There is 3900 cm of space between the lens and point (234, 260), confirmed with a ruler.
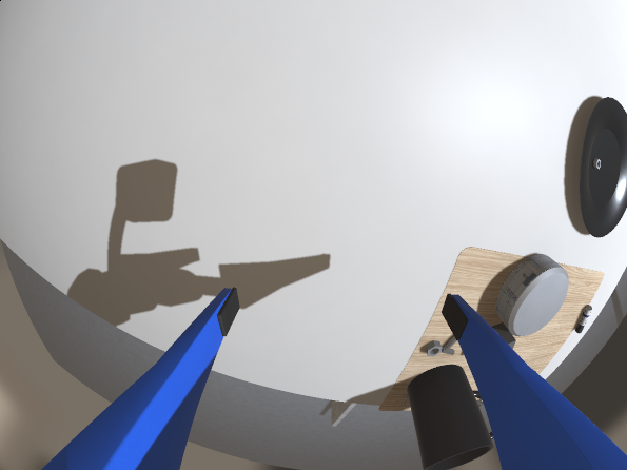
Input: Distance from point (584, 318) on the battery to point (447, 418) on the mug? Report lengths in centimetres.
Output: roughly 28.1 cm
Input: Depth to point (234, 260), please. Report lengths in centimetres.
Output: That 3900 cm doesn't fit this picture. I'd estimate 20 cm.
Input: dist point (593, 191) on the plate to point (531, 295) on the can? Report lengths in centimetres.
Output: About 14.7 cm apart.
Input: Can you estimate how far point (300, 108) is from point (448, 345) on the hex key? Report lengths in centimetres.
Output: I get 26.1 cm.
